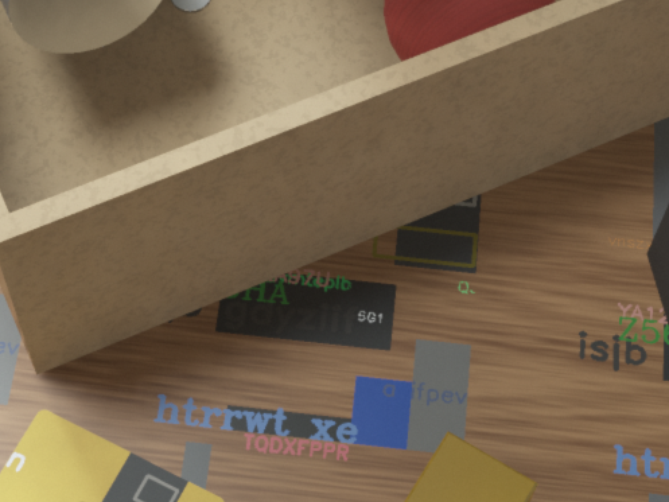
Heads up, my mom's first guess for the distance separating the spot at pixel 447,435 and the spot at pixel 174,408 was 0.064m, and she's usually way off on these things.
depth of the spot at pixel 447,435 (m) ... 0.64
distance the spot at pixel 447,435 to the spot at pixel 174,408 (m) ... 0.117
